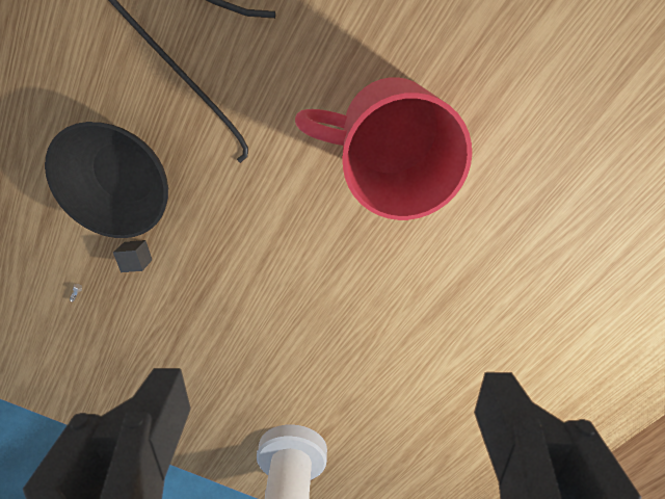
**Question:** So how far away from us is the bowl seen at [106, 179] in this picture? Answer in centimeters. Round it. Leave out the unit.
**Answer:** 38

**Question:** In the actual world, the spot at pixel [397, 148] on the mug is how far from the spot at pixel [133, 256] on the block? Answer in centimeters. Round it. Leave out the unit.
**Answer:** 27

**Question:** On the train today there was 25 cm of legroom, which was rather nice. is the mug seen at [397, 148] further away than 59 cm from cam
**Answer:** No

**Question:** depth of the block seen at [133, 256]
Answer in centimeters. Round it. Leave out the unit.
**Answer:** 39

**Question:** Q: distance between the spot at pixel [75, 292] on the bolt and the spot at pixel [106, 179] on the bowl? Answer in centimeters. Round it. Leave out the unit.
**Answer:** 14

